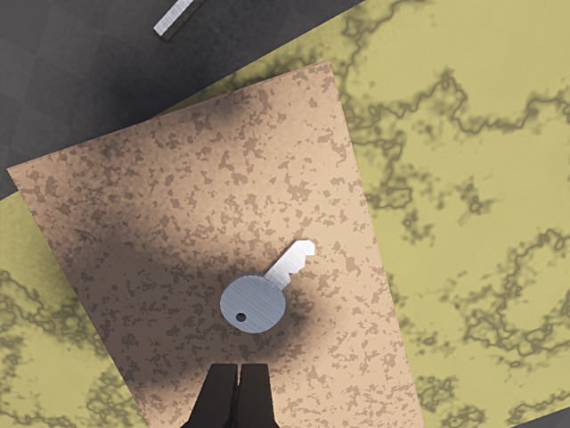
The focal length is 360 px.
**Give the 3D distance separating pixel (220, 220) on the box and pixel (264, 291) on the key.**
approximately 3 centimetres

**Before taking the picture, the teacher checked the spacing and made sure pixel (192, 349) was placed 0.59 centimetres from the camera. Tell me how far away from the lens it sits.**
About 14.5 centimetres, going by the photo. Is 0.59 centimetres a typo?

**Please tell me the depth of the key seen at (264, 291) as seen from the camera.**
approximately 13.3 centimetres

